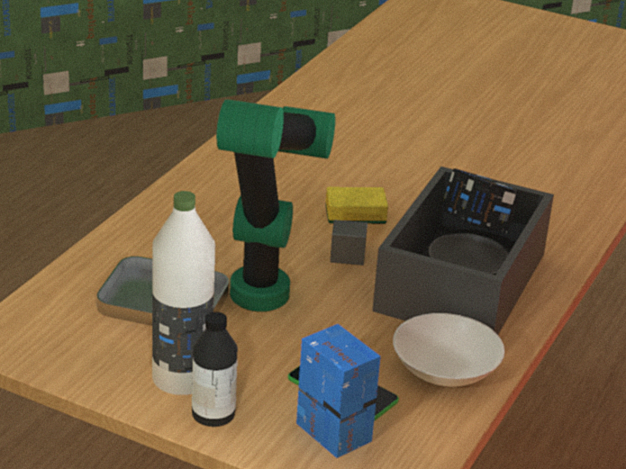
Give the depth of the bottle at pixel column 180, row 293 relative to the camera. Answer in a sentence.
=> I'd estimate 2.06 metres.
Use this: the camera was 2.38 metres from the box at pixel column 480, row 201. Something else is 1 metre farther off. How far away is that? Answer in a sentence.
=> Going by the figure you gave, it's 3.38 metres.
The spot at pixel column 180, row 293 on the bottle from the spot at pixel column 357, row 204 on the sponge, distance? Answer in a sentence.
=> I get 0.6 metres.
